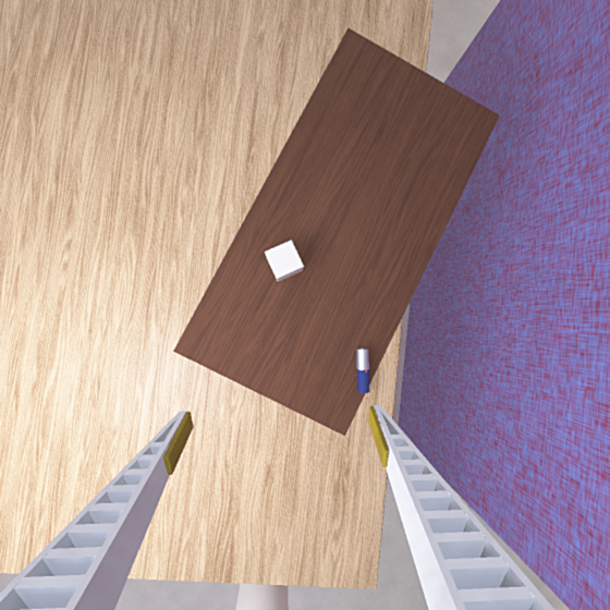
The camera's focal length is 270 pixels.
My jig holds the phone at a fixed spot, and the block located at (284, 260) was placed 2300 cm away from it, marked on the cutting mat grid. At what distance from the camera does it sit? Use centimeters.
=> It looks closer to 38.4 cm, so I'd double-check that 2300 cm.
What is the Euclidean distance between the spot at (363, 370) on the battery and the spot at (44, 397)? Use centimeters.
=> Roughly 46.3 cm.
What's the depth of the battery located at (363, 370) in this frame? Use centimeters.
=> I'd say 41 cm.
